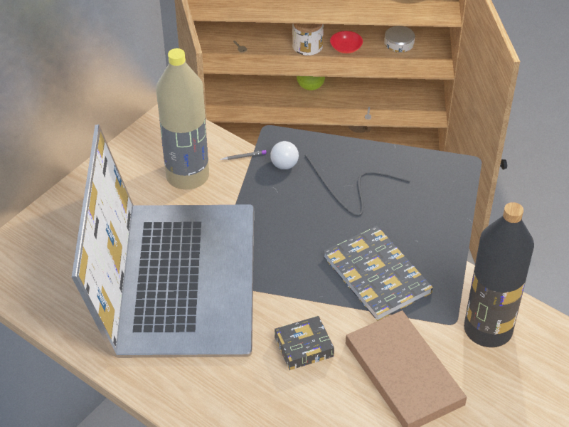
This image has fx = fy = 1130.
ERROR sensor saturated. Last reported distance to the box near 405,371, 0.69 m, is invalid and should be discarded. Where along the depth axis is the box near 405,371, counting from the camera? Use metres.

1.93

